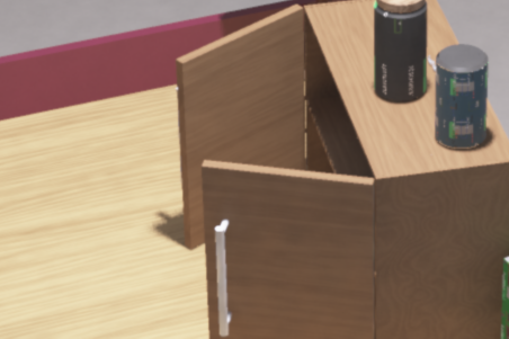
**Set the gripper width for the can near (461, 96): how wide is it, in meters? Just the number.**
0.07

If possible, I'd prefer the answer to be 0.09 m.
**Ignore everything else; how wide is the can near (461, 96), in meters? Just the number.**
0.07

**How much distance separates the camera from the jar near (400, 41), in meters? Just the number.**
3.12

